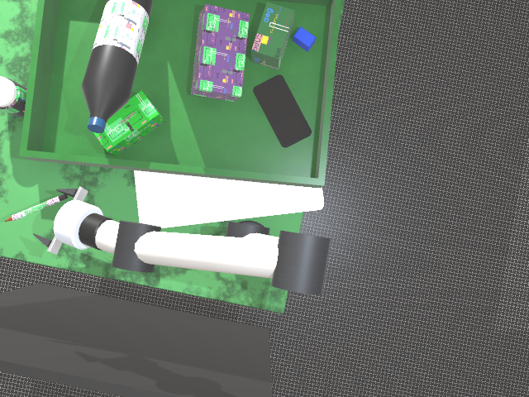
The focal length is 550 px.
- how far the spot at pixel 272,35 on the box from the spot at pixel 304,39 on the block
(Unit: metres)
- 0.08 m
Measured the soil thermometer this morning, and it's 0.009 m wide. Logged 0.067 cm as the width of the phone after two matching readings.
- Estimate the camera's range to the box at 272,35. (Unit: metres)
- 1.076 m
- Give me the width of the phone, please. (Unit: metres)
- That 0.067 cm doesn't fit this picture. I'd estimate 0.067 m.
